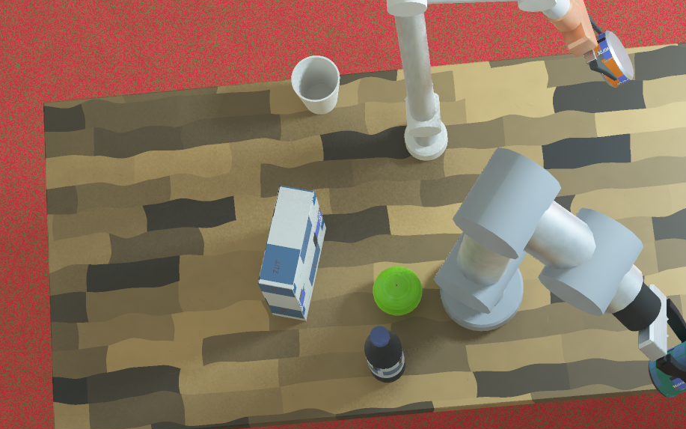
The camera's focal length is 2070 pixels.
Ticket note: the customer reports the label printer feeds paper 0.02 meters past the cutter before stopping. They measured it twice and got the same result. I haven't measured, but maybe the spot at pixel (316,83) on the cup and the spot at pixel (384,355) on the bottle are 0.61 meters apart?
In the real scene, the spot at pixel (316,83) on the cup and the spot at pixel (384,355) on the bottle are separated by 0.55 meters, point to point.
